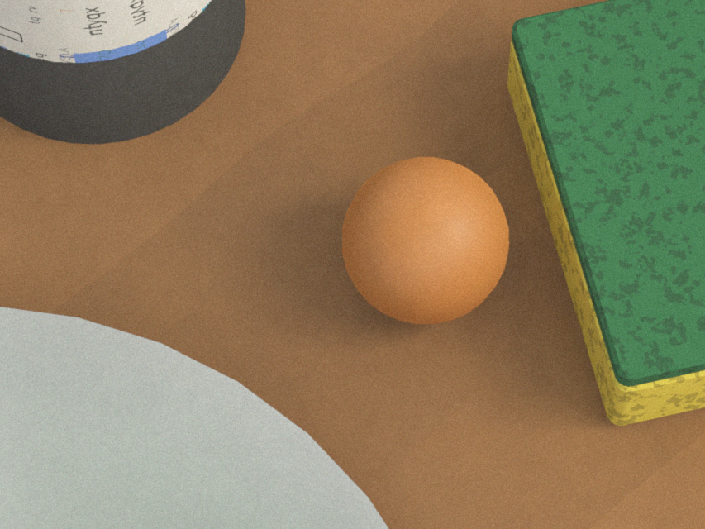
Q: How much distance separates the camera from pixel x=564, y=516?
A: 62.5 cm
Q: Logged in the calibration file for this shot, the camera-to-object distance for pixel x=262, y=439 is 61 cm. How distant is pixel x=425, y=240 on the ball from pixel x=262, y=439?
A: 5.9 cm
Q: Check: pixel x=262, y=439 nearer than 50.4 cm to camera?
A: no
